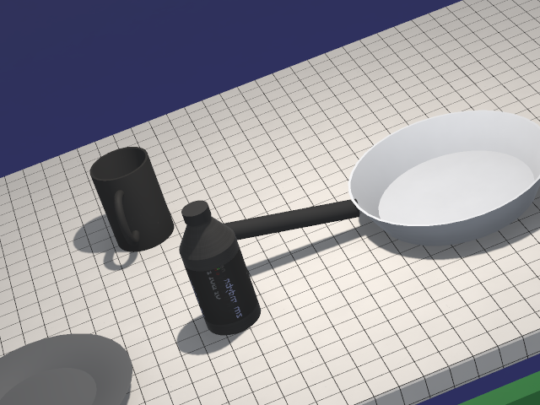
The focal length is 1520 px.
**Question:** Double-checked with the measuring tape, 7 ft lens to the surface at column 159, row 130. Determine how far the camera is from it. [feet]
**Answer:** The camera is 7 ft from the surface at column 159, row 130.

